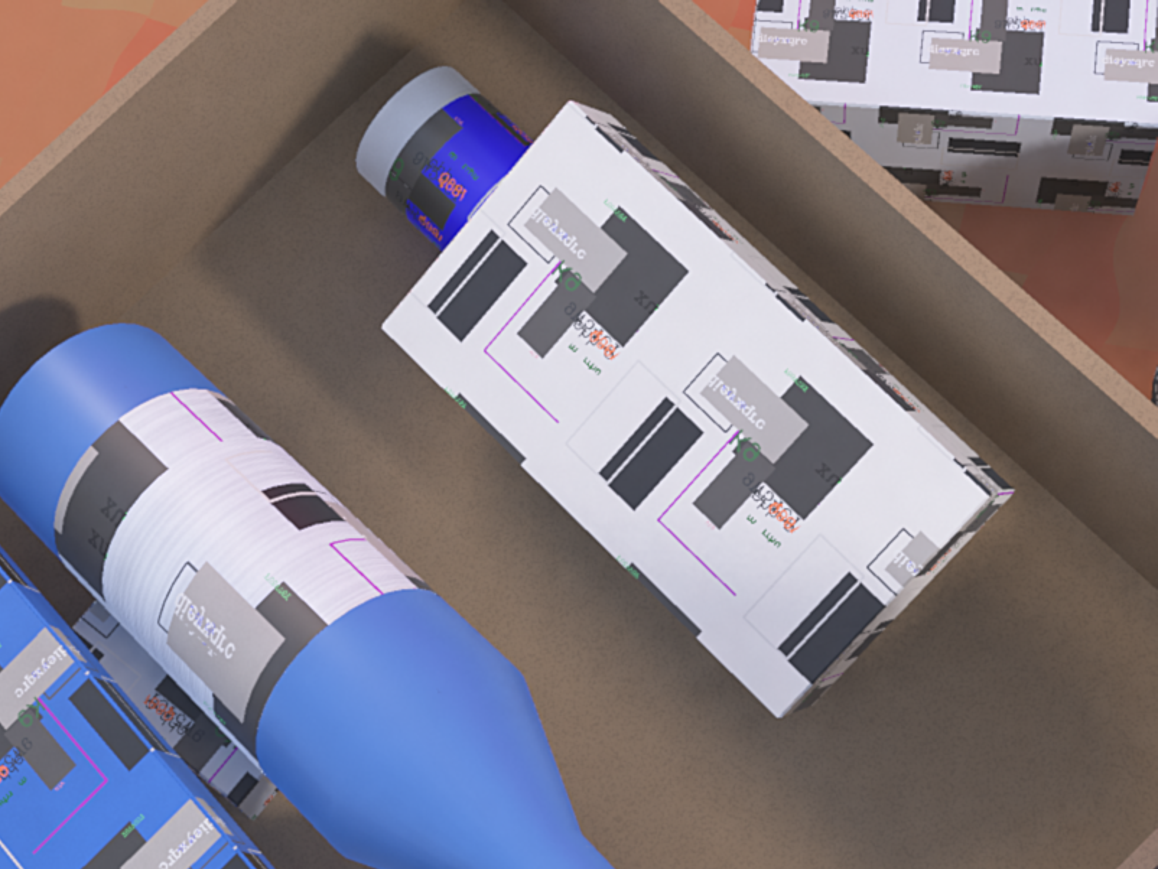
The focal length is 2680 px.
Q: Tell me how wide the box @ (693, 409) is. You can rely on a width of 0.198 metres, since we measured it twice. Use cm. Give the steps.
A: Actual size ≈ 19.8 cm (from the question)
No estimate is needed, so the answer is 19.8 cm.
